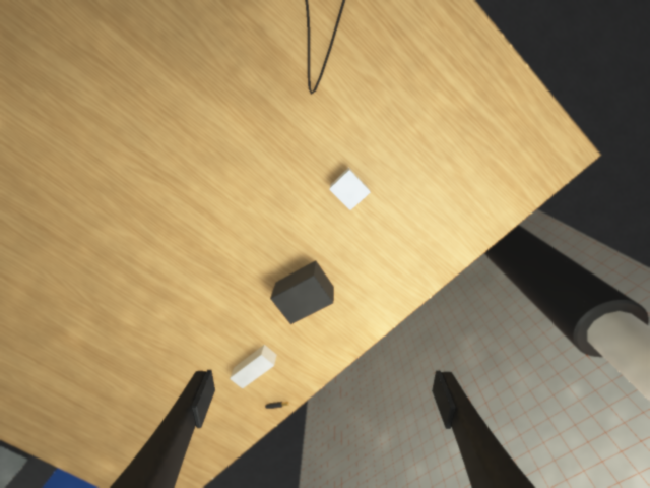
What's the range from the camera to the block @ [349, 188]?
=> About 14.1in.
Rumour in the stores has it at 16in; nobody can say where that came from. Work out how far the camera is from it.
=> About 14.1in.
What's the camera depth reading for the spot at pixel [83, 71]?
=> About 13.4in.
